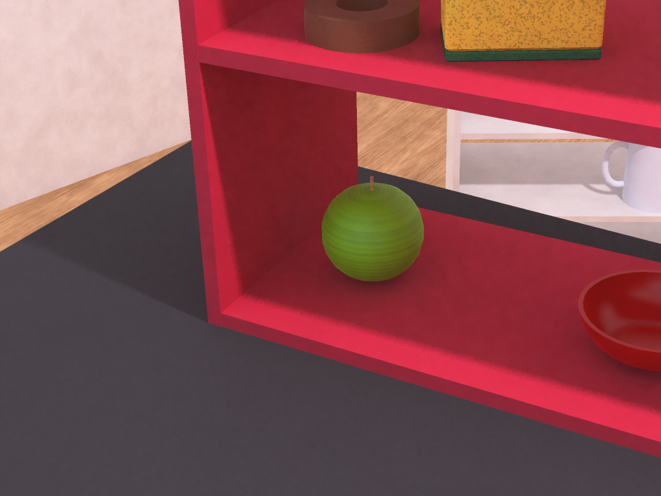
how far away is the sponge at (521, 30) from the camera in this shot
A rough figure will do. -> 69 centimeters
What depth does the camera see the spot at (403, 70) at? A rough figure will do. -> 69 centimeters
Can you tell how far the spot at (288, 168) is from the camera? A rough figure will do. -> 87 centimeters
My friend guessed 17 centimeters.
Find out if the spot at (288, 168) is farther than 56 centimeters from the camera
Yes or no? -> yes
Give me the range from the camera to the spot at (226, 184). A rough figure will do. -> 80 centimeters
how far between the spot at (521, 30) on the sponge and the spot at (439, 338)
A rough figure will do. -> 22 centimeters
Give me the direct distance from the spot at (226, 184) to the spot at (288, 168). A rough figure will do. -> 8 centimeters
